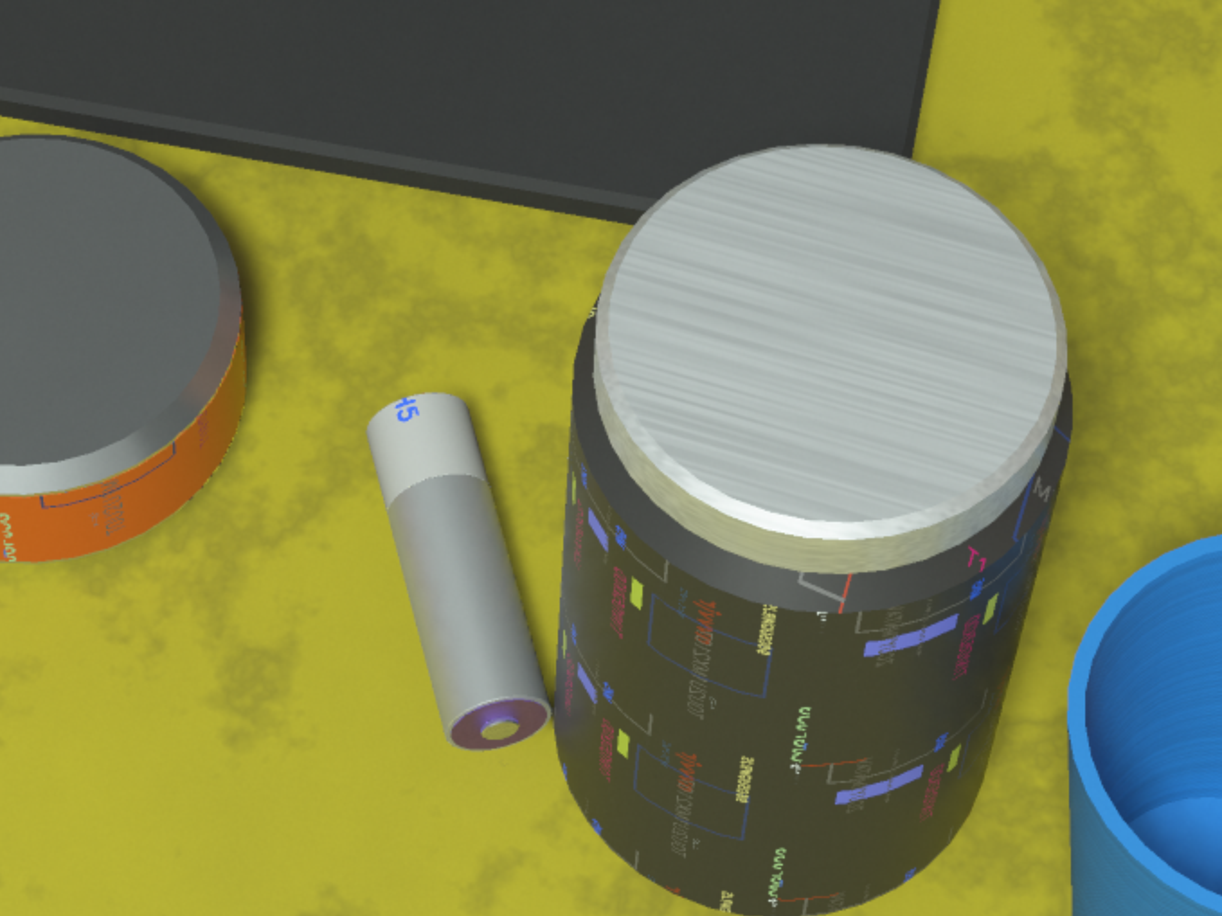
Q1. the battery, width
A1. 20 mm

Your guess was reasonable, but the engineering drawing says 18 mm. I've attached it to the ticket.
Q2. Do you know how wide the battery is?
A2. 18 mm

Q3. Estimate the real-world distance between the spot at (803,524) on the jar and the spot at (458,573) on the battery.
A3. 131 mm

